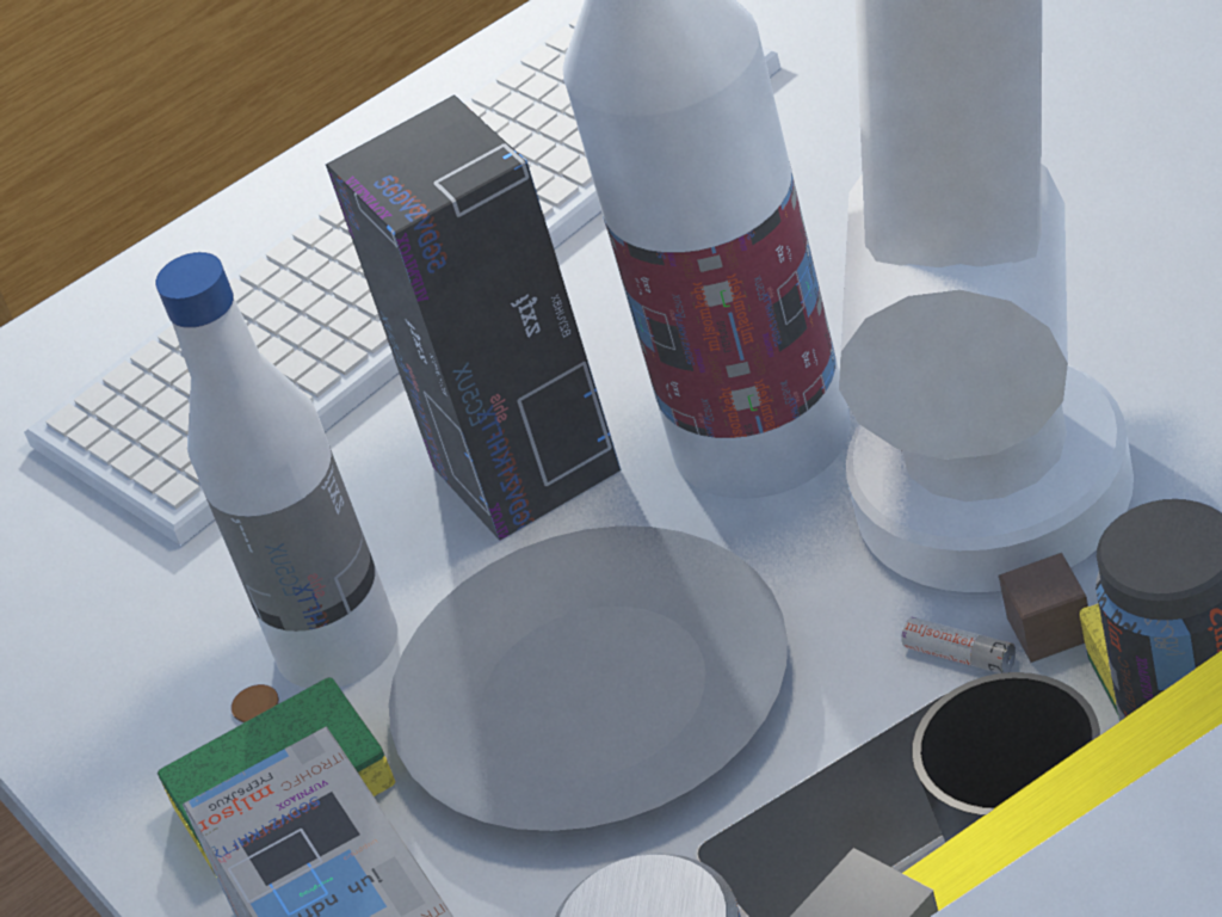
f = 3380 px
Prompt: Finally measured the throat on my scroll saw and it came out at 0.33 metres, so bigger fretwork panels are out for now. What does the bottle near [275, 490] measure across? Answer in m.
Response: 0.06

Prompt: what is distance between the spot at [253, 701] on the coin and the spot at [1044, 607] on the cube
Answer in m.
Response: 0.37

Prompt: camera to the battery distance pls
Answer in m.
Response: 1.49

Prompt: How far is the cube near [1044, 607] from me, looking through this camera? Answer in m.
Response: 1.47

